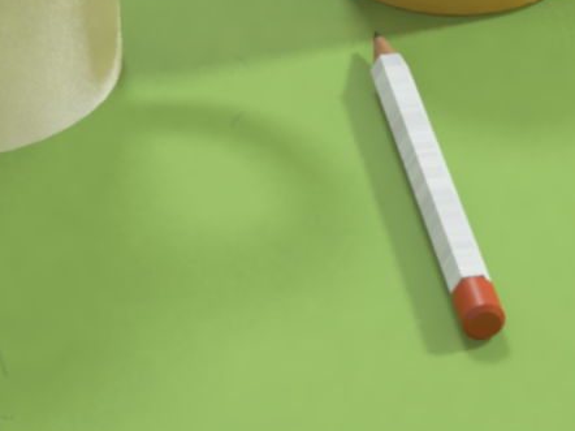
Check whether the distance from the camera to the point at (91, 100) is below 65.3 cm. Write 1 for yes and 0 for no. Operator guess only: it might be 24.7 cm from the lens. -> 1
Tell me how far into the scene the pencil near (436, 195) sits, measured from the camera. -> 45.2 cm.
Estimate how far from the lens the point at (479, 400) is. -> 41.5 cm.
